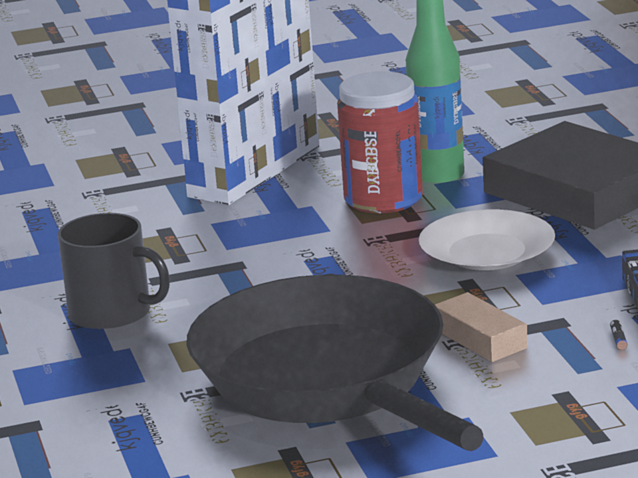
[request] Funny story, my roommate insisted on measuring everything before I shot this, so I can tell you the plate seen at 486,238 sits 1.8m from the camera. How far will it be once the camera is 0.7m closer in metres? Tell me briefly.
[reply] It works out to 1.1m.
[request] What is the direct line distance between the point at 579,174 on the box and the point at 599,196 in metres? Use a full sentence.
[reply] The vector from the point at 579,174 on the box to the point at 599,196 has a length of 0.04m.
